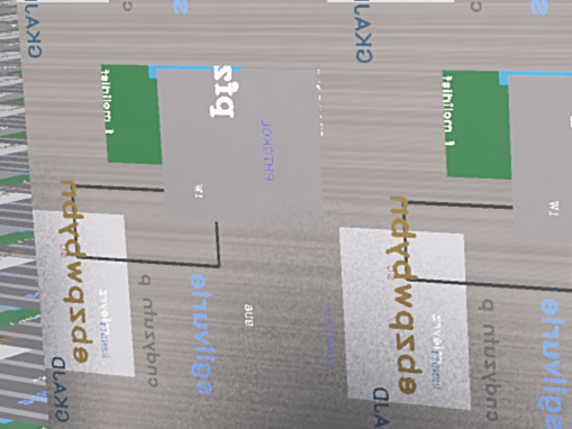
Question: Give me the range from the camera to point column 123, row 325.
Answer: 0.68 metres

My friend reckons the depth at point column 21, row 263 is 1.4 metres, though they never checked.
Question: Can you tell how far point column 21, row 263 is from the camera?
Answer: 1.321 metres

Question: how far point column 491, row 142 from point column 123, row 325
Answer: 0.135 metres

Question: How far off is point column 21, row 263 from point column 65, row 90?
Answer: 0.654 metres

